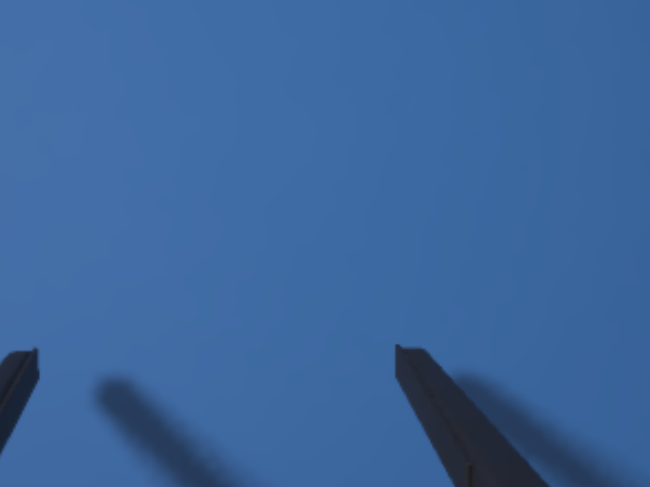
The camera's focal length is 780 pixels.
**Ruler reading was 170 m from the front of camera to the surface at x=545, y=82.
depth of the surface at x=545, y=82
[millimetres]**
I think there's been a mix-up: it looks like 170 mm, not 170 m.

